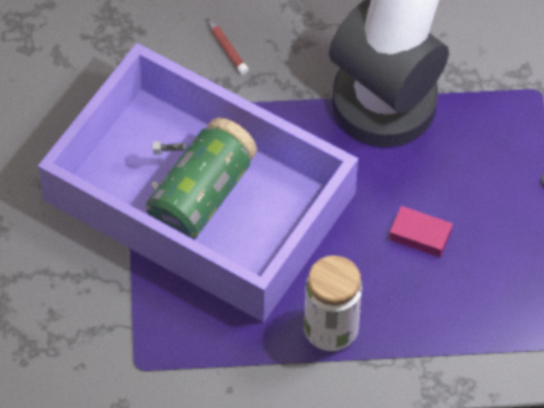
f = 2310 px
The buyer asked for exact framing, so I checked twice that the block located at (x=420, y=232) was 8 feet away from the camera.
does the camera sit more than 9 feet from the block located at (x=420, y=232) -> no
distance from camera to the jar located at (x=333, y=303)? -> 8 feet from the camera.
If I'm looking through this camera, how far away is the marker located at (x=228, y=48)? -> It's 8 feet away.
